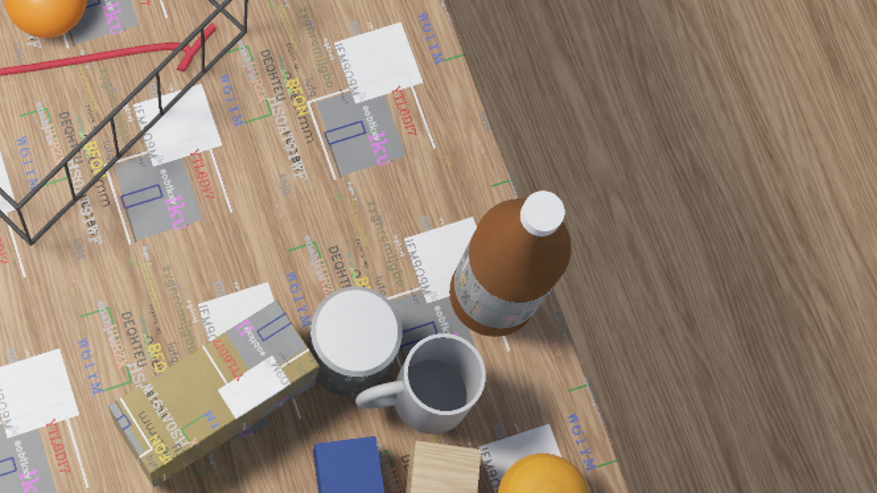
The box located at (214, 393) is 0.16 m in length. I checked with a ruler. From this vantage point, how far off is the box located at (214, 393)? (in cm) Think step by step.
Physical size ≈ 16.0 cm (given)
Opposite edges: (128, 448), (301, 338)
Size in pixels = √((301 - 128)² + (448 - 338)²) = 205 px
Focal length ≈ 2140 px
Distance = focal length · physical size / size in pixels = 2140 · 16.0 / 205 = 167.0 cm
